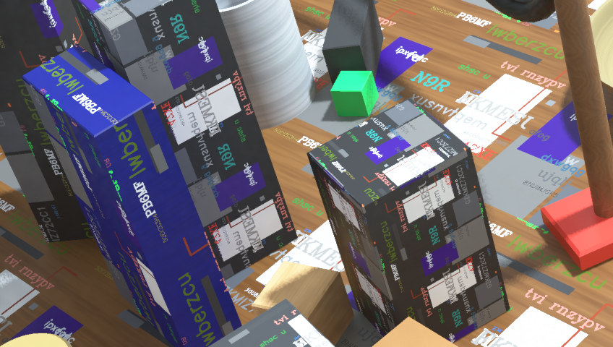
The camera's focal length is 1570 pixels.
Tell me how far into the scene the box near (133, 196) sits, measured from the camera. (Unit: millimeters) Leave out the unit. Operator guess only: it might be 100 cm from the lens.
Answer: 893
